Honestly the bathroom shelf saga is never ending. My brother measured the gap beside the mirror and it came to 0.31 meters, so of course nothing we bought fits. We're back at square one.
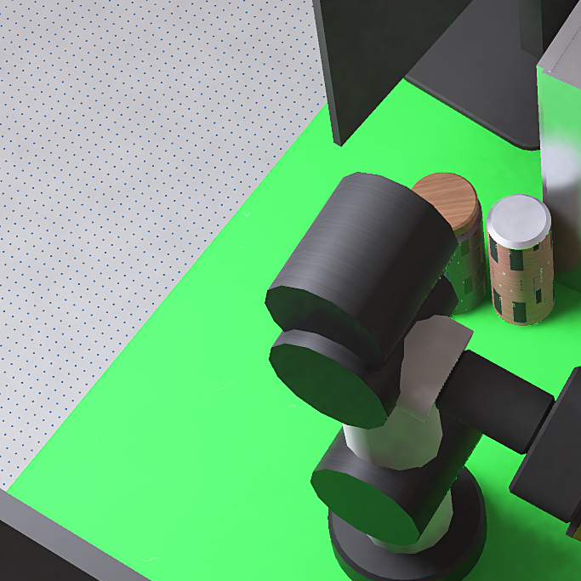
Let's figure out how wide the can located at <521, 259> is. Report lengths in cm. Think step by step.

Distance from the camera ≈ 262.3 cm
Edges: (489, 261), (552, 258)
Size in pixels = √((552 - 489)² + (261 - 258)²) = 63 px
Focal length ≈ 3190 px
Actual size = distance from the camera × size in pixels / focal length = 262.3 × 63 / 3190 = 5.2 cm
